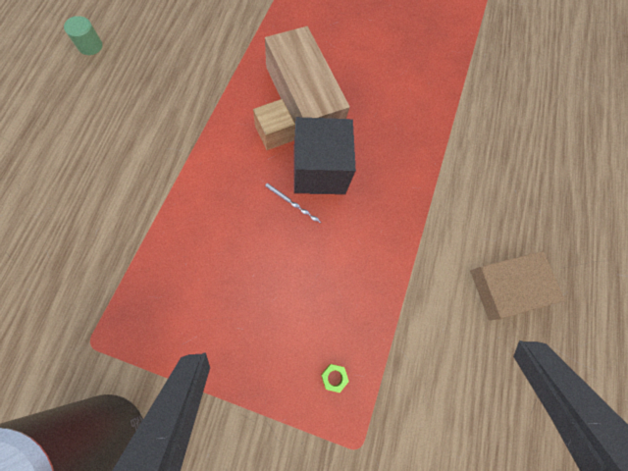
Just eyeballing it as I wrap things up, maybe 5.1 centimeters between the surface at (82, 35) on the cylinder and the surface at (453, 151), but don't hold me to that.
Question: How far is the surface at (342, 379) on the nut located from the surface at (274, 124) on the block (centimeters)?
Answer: 23.1 centimeters.

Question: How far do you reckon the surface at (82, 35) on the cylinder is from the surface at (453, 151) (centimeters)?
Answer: 38.7 centimeters.

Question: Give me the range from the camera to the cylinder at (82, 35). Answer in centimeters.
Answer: 34.3 centimeters.

